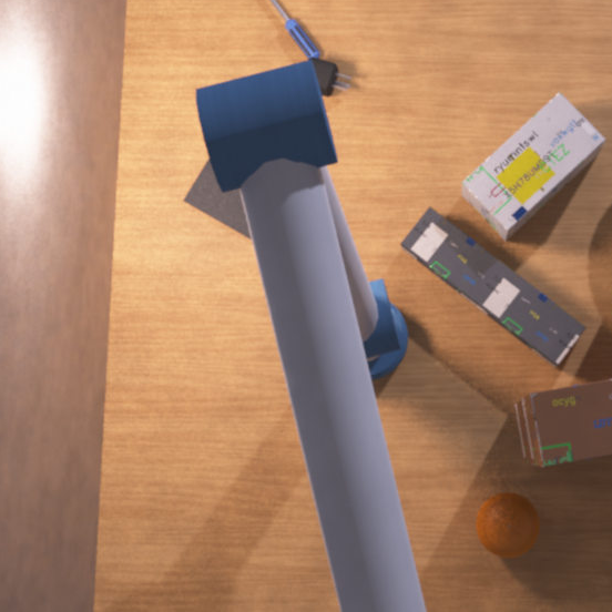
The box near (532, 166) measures 0.07 meters across.
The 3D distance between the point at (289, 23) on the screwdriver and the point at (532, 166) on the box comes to 0.3 meters.
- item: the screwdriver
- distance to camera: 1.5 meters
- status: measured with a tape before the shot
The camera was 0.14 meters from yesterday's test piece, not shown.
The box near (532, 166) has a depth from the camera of 1.41 meters.
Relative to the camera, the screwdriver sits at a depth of 1.5 meters.
